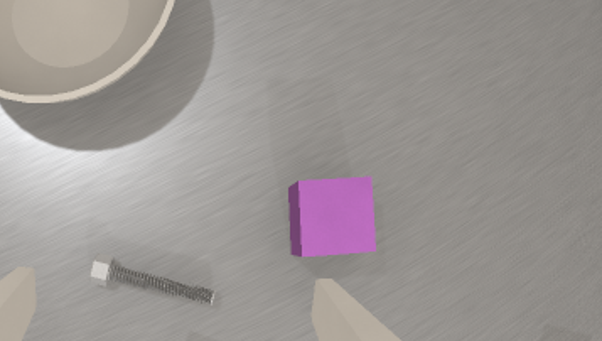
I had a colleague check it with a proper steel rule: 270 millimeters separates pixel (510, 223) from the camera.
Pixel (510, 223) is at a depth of 270 millimeters.
